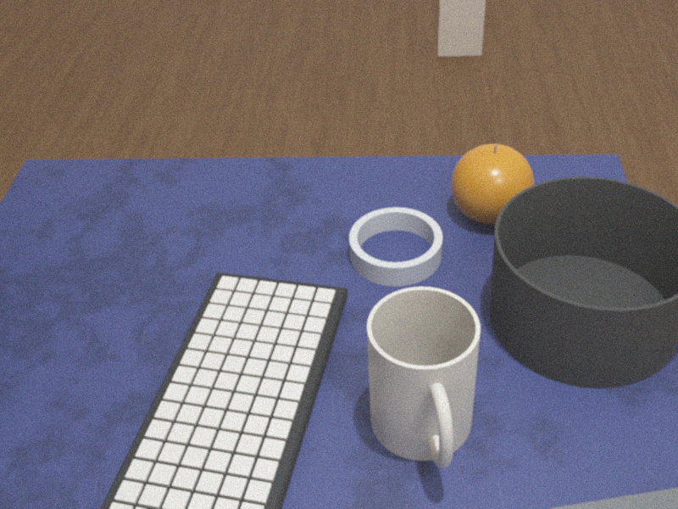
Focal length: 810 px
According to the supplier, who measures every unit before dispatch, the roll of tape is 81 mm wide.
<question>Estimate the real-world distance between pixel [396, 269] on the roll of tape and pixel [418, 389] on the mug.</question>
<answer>About 189 mm</answer>
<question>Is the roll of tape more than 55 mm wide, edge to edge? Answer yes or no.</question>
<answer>Yes</answer>
